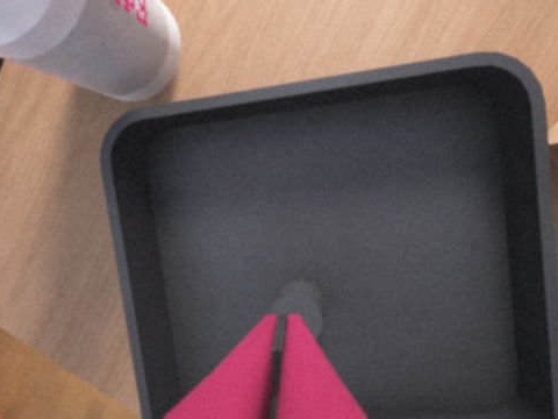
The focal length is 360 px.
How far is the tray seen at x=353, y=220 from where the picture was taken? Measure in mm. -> 203mm
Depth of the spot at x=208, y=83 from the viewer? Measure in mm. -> 213mm
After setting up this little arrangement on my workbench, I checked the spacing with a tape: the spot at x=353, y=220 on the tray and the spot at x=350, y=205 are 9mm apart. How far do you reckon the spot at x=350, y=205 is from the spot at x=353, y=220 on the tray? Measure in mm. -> 9mm
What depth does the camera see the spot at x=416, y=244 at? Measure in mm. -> 199mm
